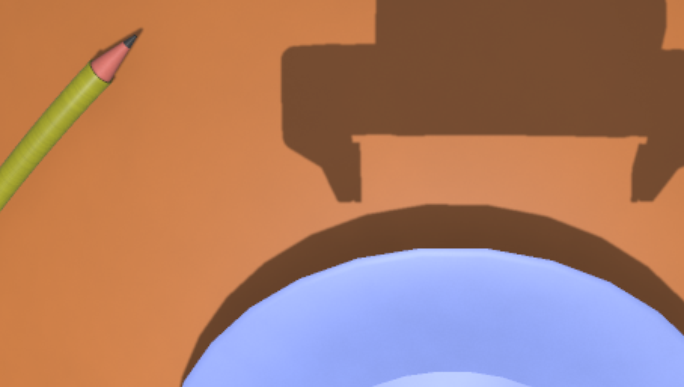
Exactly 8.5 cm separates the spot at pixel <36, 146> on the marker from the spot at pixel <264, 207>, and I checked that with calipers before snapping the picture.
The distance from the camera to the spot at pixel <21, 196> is 20.2 cm.
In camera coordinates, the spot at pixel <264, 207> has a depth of 18.3 cm.
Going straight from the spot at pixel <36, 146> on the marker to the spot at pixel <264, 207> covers 8.5 cm.
